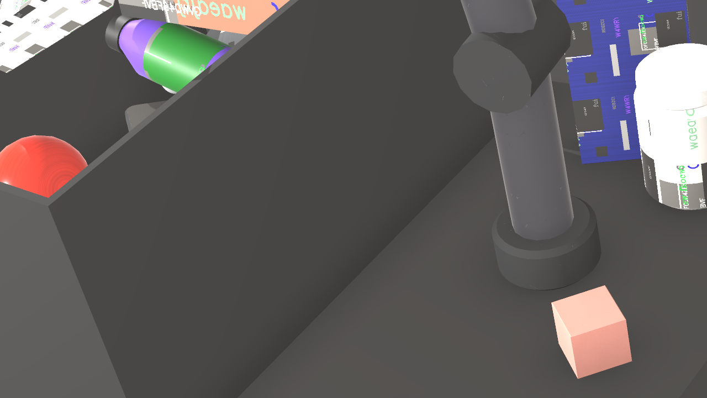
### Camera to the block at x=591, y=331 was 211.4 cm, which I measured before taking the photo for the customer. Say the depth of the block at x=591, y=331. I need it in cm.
211.4 cm

